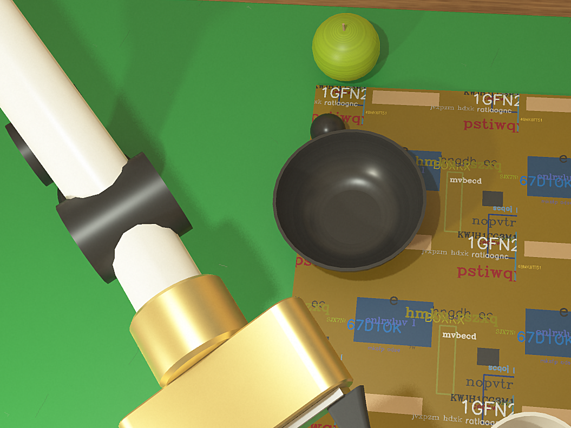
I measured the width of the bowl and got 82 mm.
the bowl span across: 82 mm
